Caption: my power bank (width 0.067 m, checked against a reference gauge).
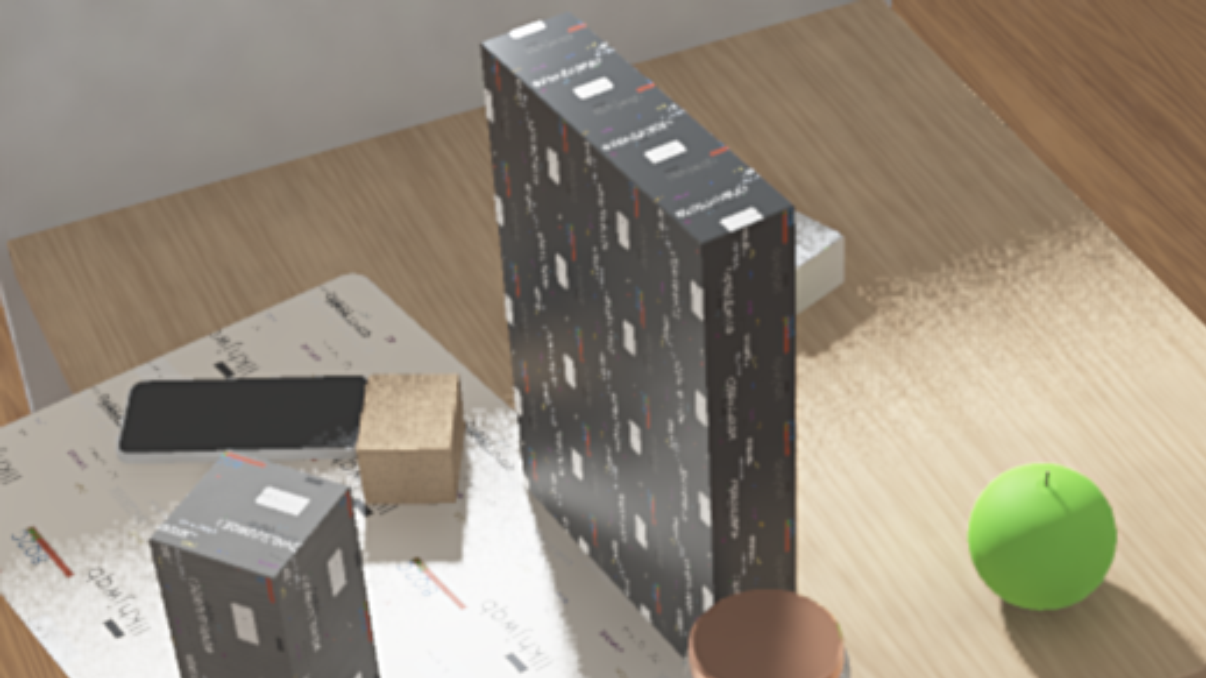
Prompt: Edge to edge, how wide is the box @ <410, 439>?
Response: about 0.06 m

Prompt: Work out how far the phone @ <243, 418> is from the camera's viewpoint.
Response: about 1.67 m

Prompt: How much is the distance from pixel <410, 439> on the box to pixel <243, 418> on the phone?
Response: about 0.13 m

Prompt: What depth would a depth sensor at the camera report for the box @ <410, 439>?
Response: about 1.6 m

